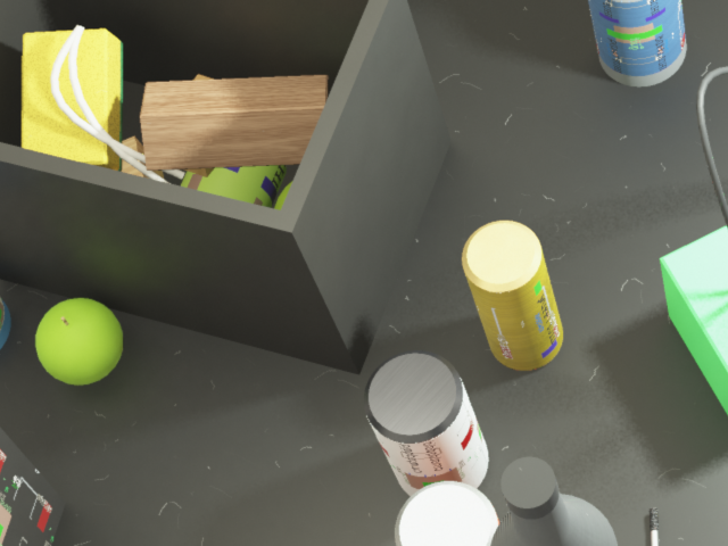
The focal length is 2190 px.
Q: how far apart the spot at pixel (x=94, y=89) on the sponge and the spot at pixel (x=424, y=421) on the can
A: Approx. 1 ft.
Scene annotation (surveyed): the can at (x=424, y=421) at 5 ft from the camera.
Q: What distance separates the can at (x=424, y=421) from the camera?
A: 5 ft.
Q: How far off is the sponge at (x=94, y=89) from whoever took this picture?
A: Approx. 5 ft.
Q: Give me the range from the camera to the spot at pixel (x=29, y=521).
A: Approx. 5 ft.
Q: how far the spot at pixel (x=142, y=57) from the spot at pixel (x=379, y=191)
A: Approx. 1 ft.
